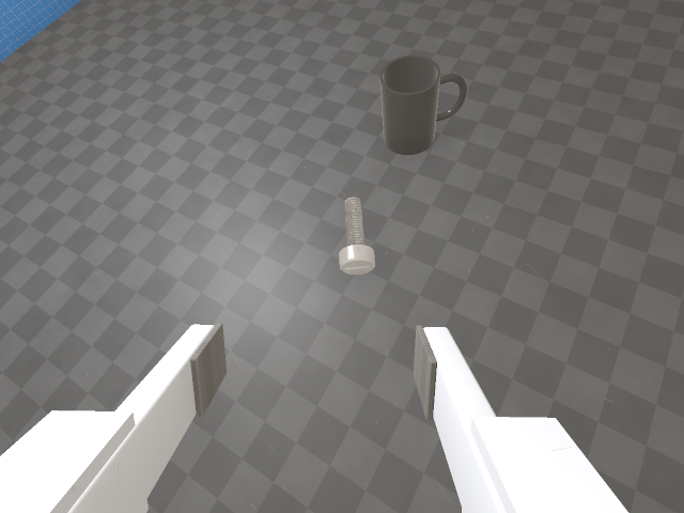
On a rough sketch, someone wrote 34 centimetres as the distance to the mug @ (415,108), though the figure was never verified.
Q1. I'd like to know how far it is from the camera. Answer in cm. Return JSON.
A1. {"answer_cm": 43.6}

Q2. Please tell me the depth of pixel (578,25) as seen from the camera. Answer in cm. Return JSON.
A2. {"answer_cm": 57.3}

